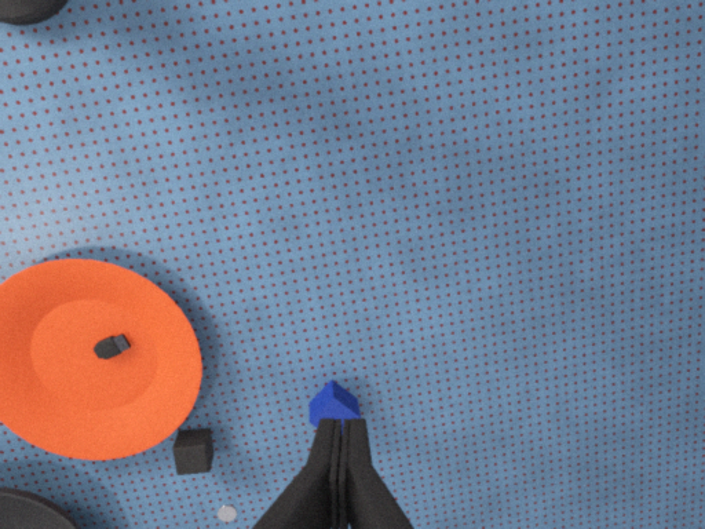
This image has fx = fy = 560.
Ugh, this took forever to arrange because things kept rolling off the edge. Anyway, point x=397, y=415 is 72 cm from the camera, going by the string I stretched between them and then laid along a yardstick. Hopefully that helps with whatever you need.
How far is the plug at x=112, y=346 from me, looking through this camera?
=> ~64.4 cm
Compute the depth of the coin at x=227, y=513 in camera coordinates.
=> ~74 cm
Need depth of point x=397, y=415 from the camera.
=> 72 cm
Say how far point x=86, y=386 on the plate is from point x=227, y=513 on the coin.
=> ~25.1 cm
